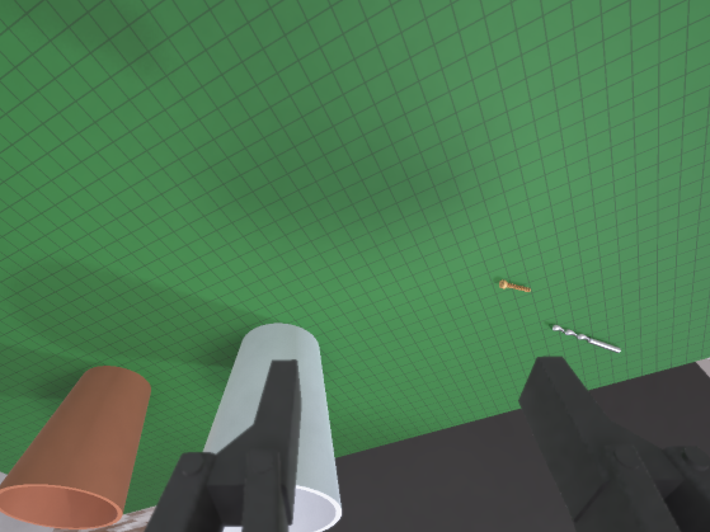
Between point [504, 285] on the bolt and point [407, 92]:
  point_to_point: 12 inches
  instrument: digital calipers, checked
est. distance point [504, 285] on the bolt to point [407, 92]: 12 inches
